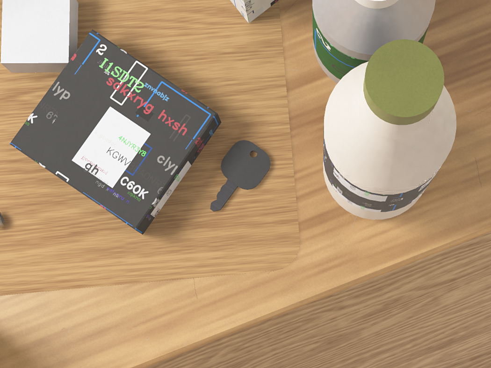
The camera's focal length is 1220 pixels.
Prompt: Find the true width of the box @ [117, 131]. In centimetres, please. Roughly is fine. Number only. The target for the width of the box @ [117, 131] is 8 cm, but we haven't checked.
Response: 9

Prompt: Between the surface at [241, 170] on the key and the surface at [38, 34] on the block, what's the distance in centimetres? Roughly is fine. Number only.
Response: 13

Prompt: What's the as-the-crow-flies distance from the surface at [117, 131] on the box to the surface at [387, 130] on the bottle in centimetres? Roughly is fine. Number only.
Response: 22

